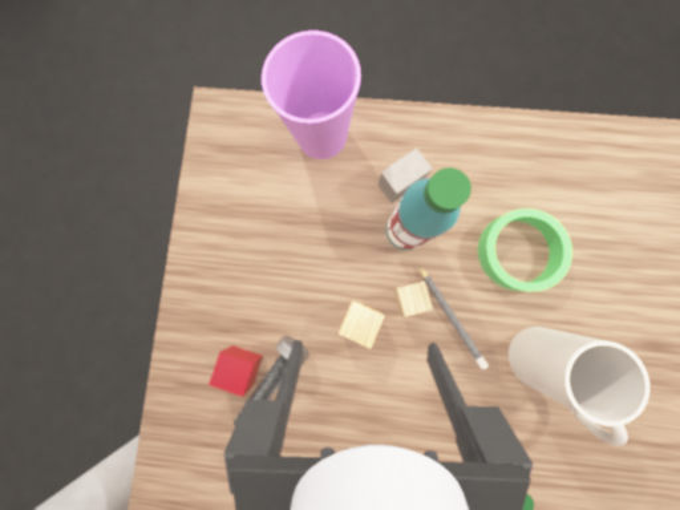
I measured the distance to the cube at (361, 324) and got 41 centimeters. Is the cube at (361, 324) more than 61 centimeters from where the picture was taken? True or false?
False
